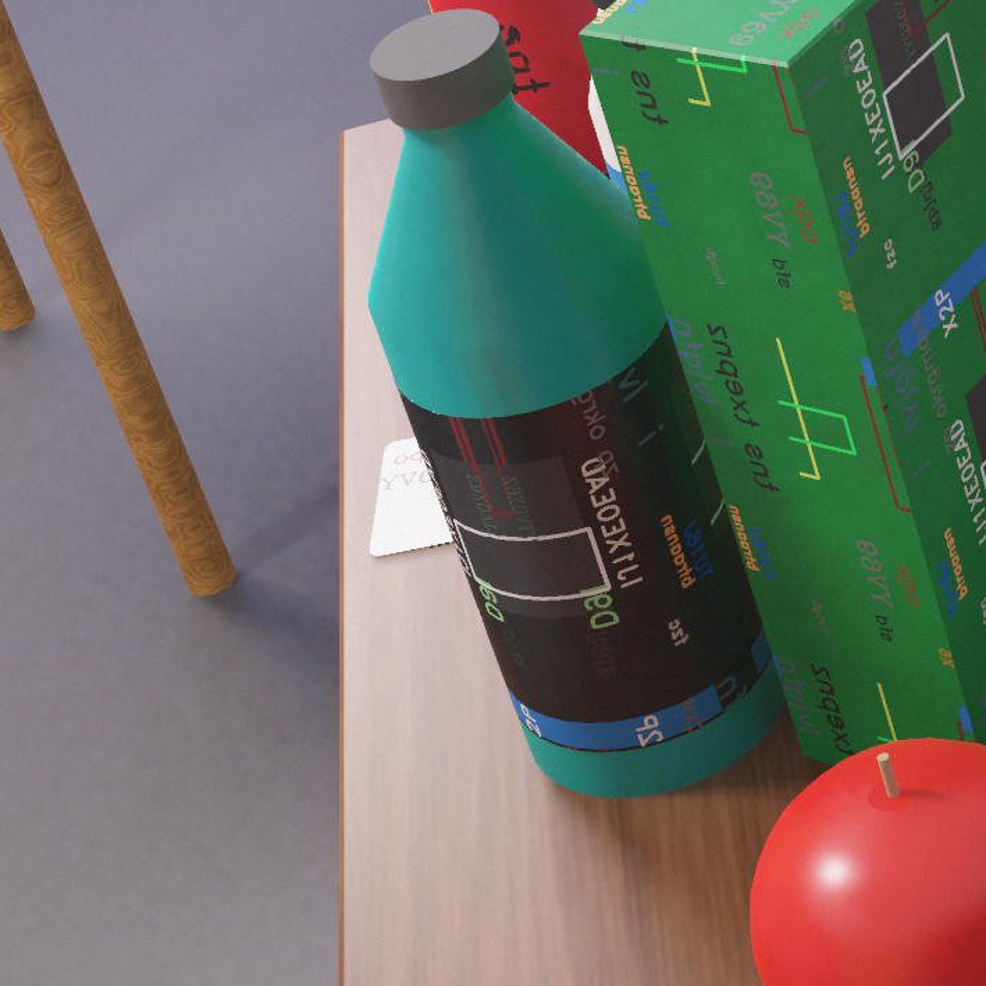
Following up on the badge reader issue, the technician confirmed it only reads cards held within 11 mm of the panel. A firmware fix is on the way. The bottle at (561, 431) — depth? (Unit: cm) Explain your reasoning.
Actual size ≈ 20.1 cm
Opposite edges: (425, 15), (667, 791)
Size in pixels = √((667 - 425)² + (791 - 15)²) = 813 px
Focal length ≈ 3690 px
Distance from the camera = focal length · actual size / size in pixels = 3690 · 20.1 / 813 = 91.2 cm
